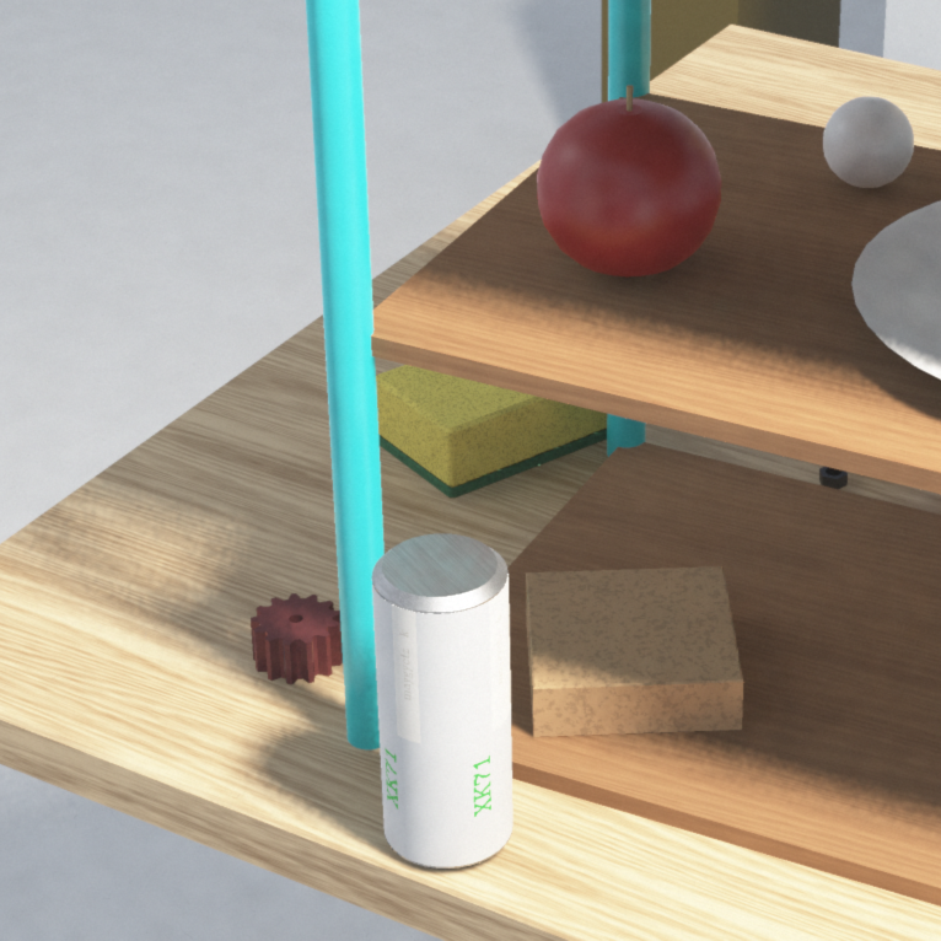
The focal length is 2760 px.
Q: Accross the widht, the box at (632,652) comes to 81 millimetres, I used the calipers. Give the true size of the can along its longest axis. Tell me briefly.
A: Along its longest axis, the can measures 126 millimetres.
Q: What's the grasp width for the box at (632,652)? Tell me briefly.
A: Measured across, the box at (632,652) comes to 81 millimetres.
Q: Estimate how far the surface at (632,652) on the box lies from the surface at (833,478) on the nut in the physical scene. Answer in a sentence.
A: Measured in 3D, the distance from the surface at (833,478) on the nut to the surface at (632,652) on the box is 197 millimetres.
